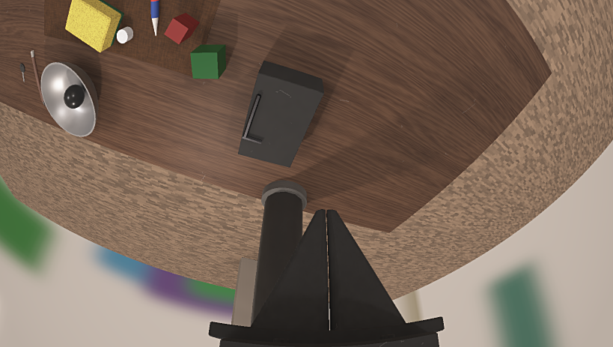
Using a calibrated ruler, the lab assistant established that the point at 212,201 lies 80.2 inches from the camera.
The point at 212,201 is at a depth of 80.2 inches.
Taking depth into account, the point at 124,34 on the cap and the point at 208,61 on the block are 5.5 inches apart.
